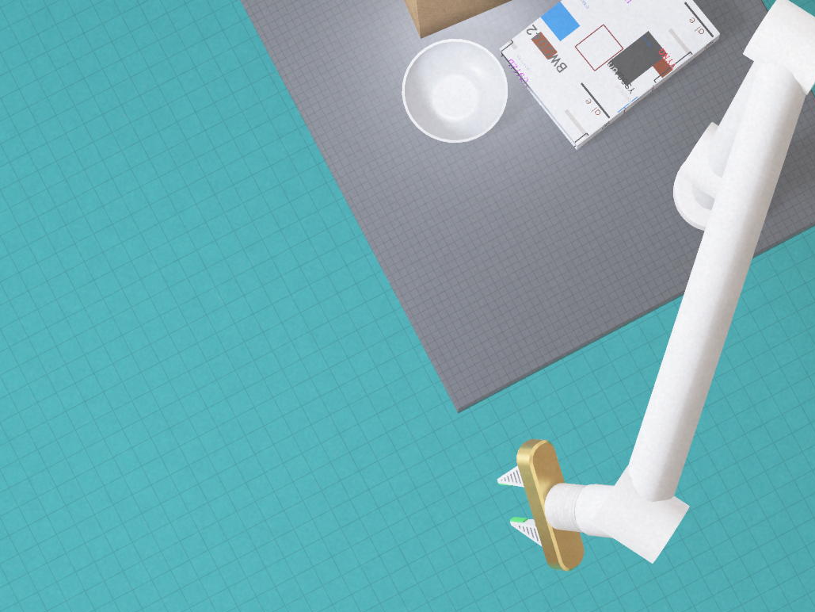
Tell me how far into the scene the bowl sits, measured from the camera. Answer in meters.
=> About 3.34 metres.
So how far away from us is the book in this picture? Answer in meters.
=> About 3.32 metres.
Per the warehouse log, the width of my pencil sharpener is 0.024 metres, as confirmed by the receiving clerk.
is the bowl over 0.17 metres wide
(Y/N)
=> N.
